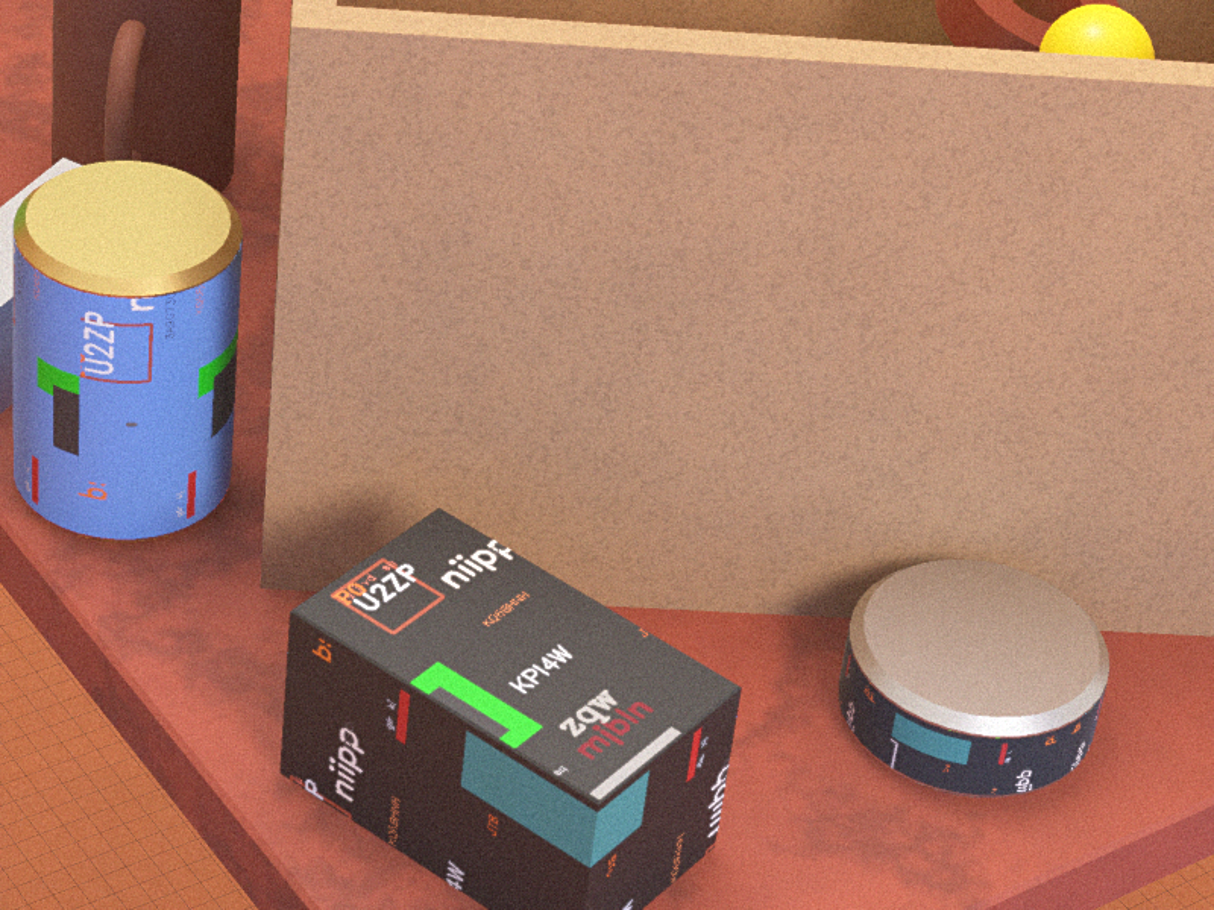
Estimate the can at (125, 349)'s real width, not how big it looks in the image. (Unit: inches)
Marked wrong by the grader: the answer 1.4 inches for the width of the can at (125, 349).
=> around 2.8 inches
